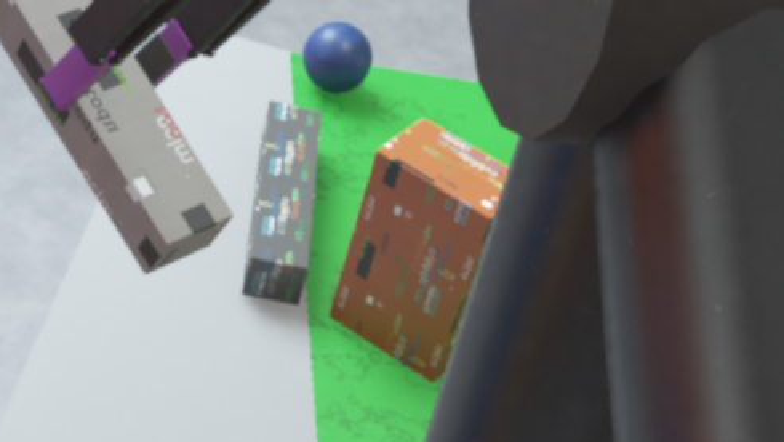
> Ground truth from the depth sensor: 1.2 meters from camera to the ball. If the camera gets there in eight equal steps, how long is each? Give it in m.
Going by the figure you gave, it's 0.15 meters.
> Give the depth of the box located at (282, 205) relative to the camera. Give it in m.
That's 1.08 meters.
